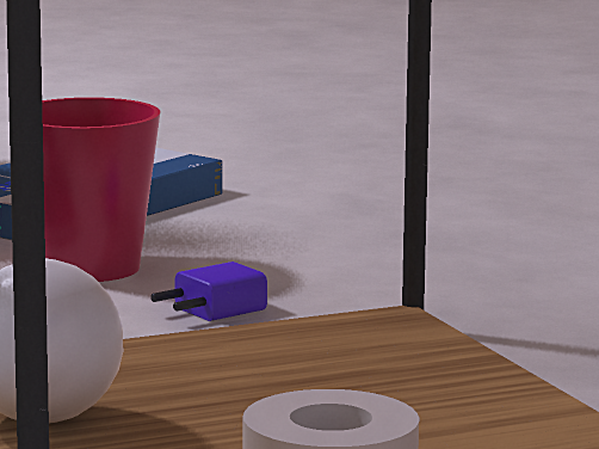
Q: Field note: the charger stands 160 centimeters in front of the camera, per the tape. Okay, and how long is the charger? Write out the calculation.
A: Distance = 160.0 cm (your figure)
Edge pixels: (175, 300), (267, 282)
Span in pixels = √((267 - 175)² + (300 - 282)²) = 94 px
Focal length ≈ 2400 px
True span = distance · span in pixels / focal length = 160.0 · 94 / 2400 = 6.3 cm
